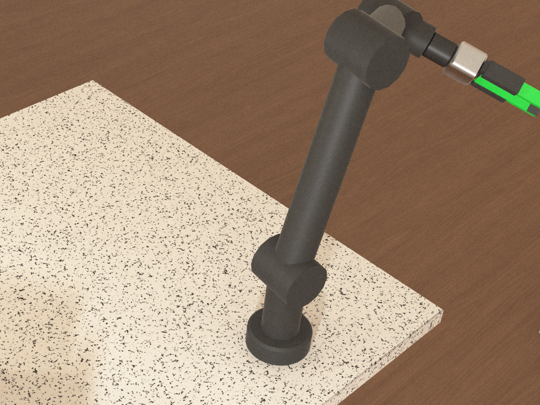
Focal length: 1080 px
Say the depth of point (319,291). About 1.51 meters
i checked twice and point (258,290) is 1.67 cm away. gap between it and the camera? That 1.67 cm doesn't fit this picture. I'd estimate 1.67 meters.
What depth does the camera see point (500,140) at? About 3.77 meters
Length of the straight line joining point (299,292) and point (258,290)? About 0.21 meters
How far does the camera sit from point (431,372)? About 2.85 meters
